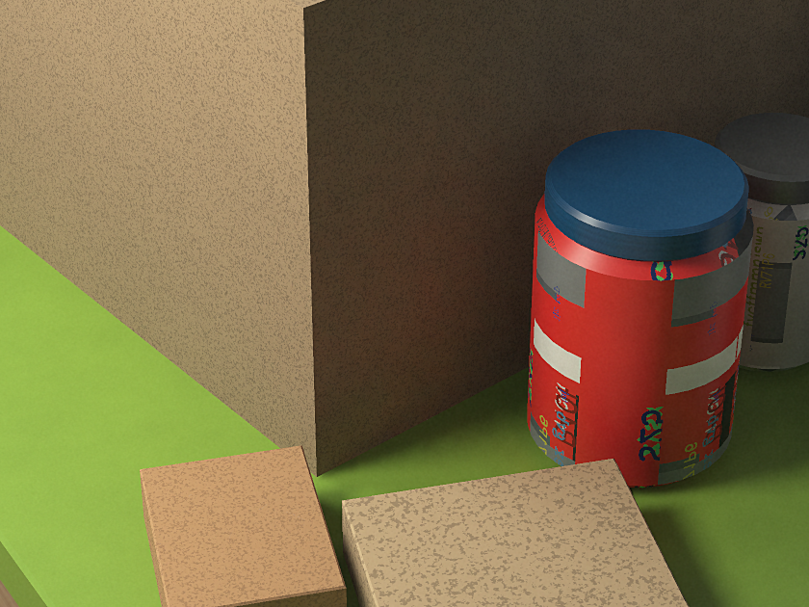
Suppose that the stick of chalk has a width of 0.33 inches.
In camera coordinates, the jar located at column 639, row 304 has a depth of 32.3 inches.
